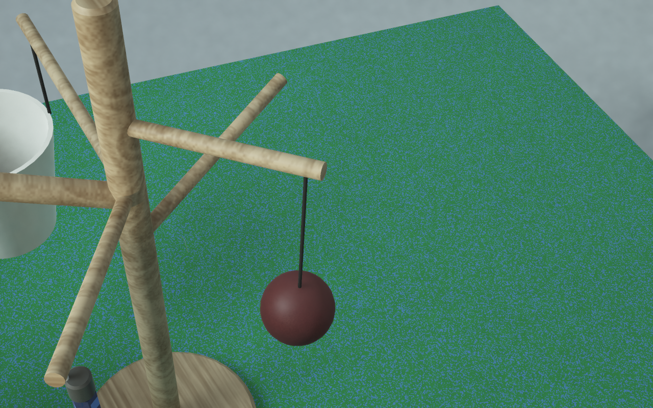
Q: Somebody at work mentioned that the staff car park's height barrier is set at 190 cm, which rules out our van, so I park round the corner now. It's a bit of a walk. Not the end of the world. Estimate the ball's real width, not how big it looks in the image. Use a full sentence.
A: For the ball, the width is 3.8 cm.
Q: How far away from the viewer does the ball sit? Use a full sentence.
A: Measured from the camera, the ball is 40.4 cm away.
